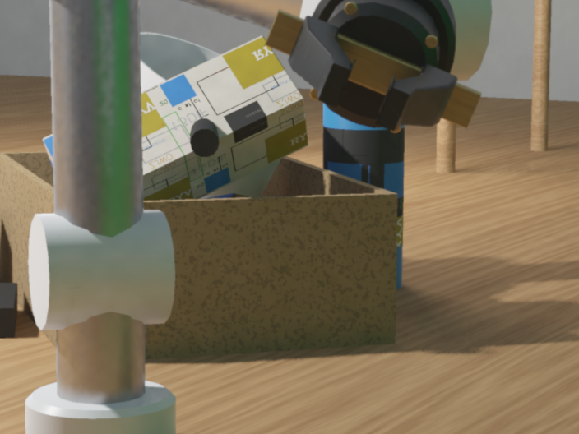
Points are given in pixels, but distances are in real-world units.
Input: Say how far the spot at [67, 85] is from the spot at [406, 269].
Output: about 75.6 centimetres
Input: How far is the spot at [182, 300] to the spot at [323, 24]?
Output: about 67.8 centimetres
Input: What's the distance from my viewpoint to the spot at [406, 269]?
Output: about 174 centimetres
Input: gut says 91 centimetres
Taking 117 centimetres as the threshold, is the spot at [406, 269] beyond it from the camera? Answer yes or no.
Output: yes
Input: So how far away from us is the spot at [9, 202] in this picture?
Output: about 157.4 centimetres
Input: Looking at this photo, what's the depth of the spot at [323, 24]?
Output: about 67.6 centimetres
